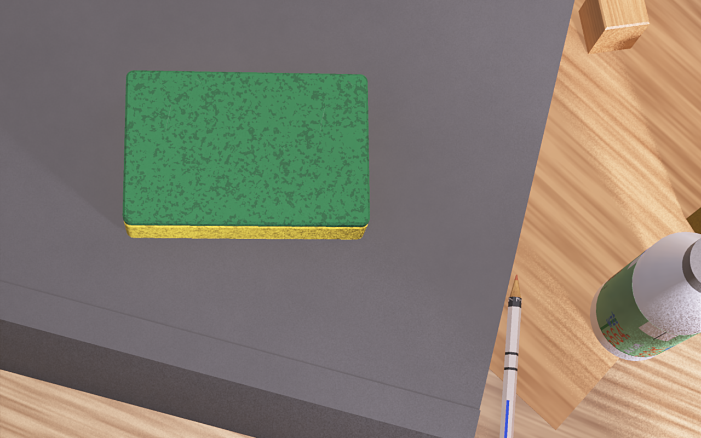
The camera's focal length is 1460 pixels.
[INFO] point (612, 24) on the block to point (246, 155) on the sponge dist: 33.3 centimetres
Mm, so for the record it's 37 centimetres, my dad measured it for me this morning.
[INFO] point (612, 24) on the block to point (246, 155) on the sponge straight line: 37 centimetres
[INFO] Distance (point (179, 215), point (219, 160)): 3.3 centimetres
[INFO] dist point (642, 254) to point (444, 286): 20.2 centimetres
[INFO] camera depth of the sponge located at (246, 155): 71 centimetres
